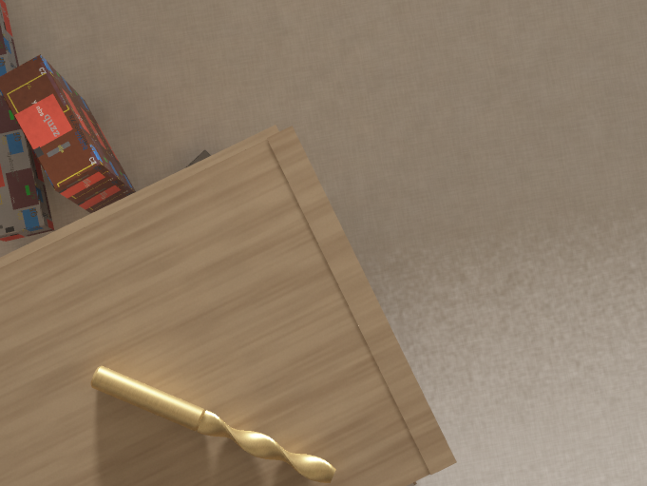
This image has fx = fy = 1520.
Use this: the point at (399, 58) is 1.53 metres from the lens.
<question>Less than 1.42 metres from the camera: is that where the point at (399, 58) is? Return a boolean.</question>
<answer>false</answer>
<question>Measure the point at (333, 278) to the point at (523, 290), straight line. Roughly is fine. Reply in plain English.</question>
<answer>I get 0.8 metres.</answer>
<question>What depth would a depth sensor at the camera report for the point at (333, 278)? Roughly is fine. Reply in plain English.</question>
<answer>It's 0.73 metres away.</answer>
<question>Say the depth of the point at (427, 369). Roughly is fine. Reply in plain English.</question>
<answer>The depth is 1.5 metres.</answer>
